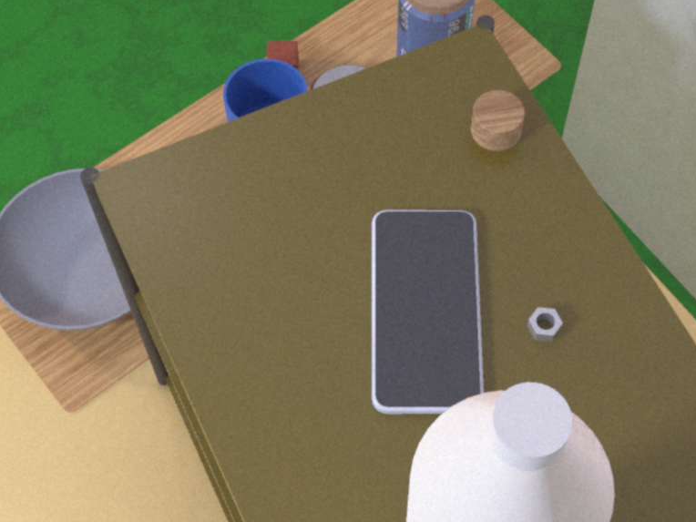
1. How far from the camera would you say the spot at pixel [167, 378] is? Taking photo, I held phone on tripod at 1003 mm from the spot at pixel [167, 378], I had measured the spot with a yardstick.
1003 mm
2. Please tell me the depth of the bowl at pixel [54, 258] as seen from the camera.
1064 mm
